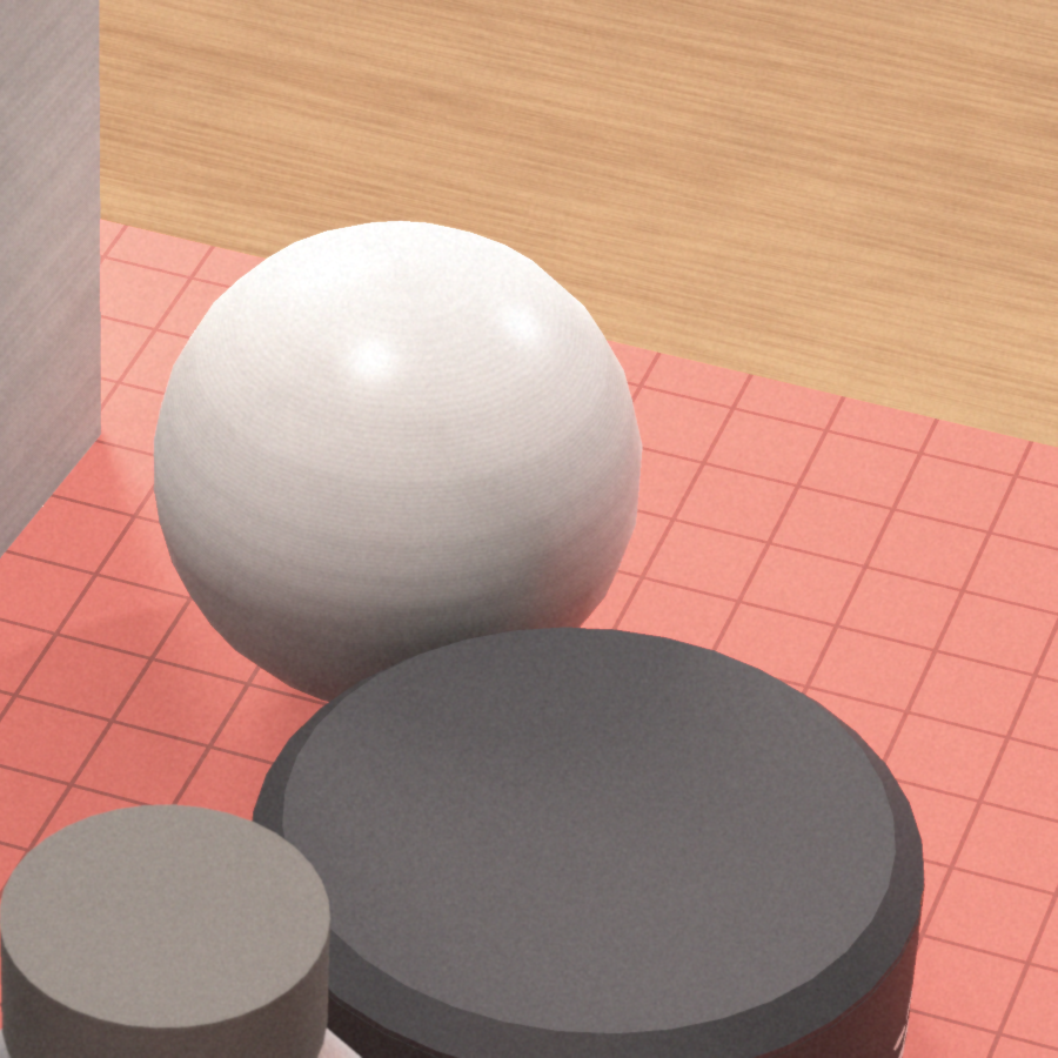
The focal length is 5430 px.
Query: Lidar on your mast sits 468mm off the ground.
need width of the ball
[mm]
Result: 65mm
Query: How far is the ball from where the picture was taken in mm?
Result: 707mm
